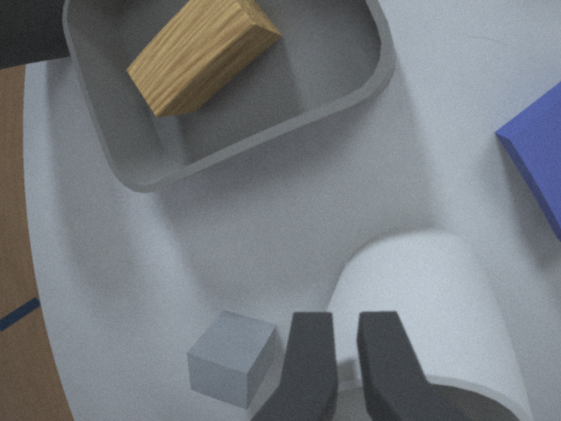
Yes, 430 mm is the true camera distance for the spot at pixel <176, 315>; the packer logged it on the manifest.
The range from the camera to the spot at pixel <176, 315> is 430 mm.
